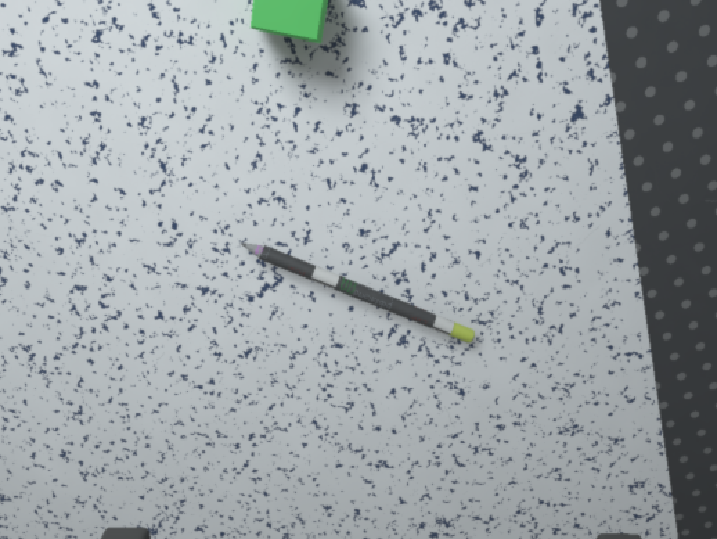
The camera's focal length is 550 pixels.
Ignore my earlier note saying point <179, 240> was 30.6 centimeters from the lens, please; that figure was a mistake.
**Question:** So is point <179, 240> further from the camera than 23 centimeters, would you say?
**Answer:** Yep

